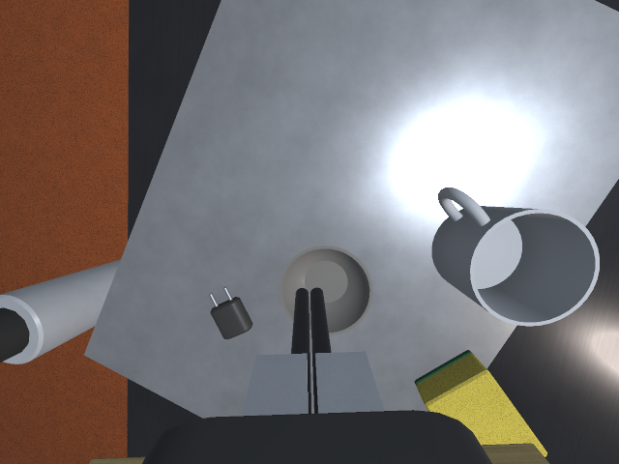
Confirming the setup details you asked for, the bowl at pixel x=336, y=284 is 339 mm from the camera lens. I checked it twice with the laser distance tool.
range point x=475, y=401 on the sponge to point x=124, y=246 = 1641 mm
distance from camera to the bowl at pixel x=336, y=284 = 339 mm
